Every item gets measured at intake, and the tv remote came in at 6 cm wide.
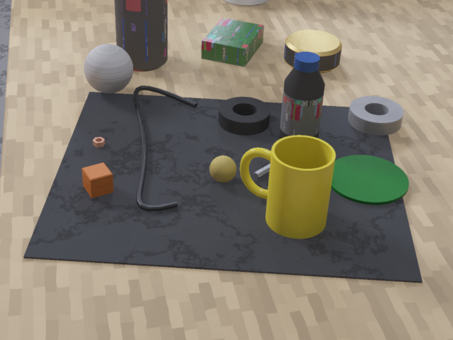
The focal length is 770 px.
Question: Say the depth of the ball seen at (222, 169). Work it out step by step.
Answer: Real size ≈ 3.1 cm
Opposite edges: (209, 169), (236, 169)
Apparent size = 236 - 209 = 27 px
Depth = focal length * real size / apparent size = 770 * 3.1 / 27 = 88.4 cm
